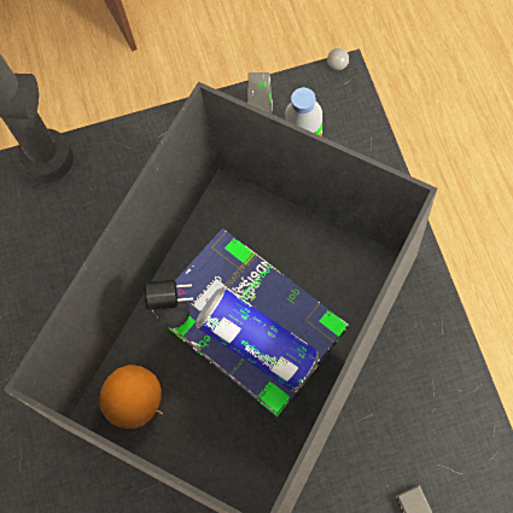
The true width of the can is 0.05 m.
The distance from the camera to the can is 0.97 m.
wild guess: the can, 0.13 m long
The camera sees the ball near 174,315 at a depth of 1.02 m.
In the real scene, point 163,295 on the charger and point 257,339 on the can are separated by 0.12 m, point to point.
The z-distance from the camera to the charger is 1 m.
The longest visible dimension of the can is 0.14 m.
